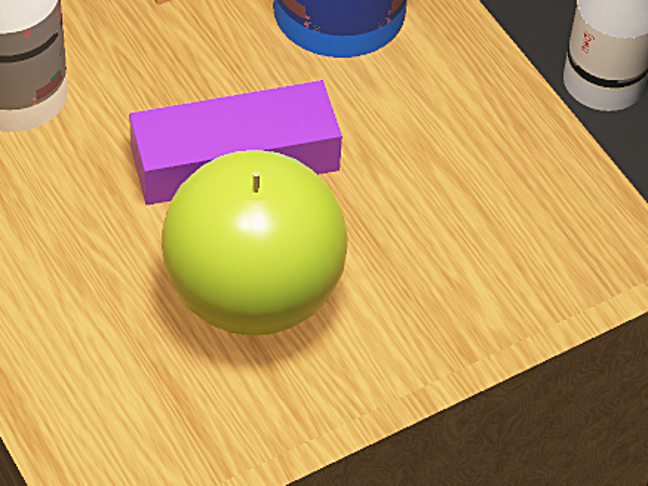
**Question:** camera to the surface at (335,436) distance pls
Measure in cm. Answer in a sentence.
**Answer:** The distance from the camera to the surface at (335,436) is 83.5 centimeters.

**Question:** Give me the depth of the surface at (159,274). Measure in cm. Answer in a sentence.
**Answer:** Along the camera's viewing axis, the surface at (159,274) is 87.8 centimeters out.

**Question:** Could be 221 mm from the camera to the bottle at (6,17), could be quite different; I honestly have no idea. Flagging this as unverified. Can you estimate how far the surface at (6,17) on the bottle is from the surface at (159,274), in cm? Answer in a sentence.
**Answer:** In the real scene, the surface at (6,17) on the bottle and the surface at (159,274) are separated by 12.4 centimeters, point to point.

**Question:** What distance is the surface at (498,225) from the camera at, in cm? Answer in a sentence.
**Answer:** The range from the camera to the surface at (498,225) is 90.1 centimeters.

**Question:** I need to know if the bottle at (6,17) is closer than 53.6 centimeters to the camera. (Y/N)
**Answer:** N.

